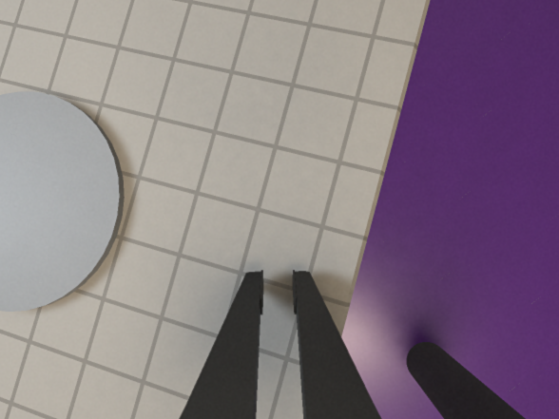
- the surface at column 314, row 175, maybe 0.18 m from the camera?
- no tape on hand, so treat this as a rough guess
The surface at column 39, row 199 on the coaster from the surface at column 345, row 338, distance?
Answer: roughly 0.705 m
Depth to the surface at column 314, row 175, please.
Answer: roughly 0.139 m
